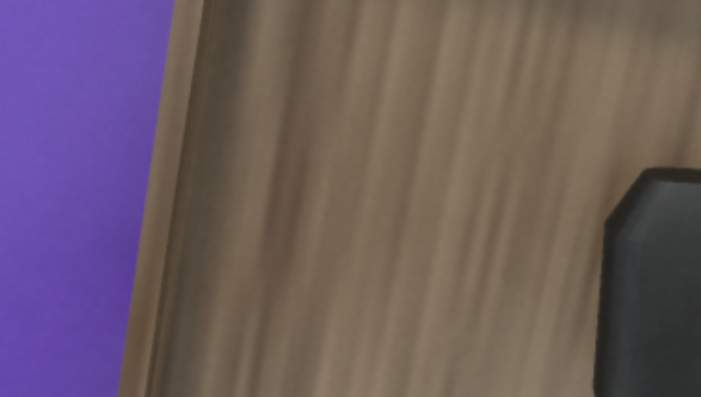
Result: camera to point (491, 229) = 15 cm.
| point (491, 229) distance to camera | 15 cm |
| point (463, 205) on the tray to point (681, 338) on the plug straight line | 2.9 cm |
